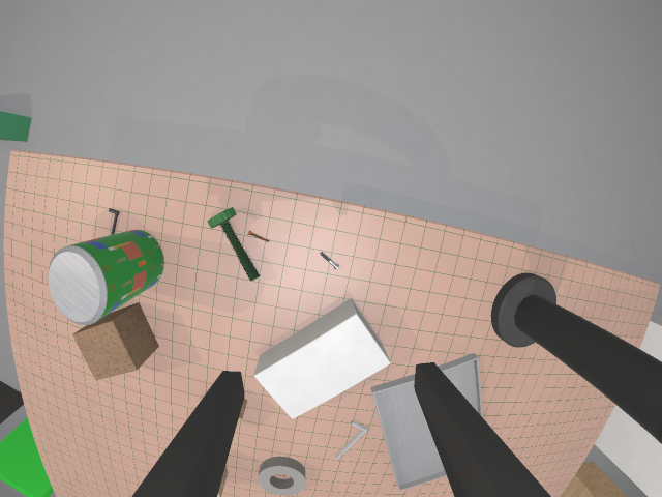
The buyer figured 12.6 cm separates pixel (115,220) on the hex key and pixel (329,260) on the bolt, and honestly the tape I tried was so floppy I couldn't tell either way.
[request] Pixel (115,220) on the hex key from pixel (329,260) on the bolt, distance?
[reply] 24 cm
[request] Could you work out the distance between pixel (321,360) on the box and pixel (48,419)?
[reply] About 48.2 cm apart.
